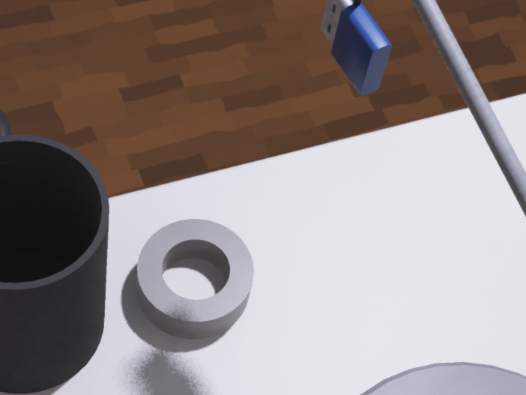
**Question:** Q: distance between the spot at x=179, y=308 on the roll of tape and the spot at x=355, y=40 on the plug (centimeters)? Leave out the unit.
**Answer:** 18.5

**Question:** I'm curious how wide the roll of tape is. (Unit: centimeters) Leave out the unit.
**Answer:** 5.3

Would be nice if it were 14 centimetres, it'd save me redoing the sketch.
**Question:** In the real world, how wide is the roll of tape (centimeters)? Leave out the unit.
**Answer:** 5.3

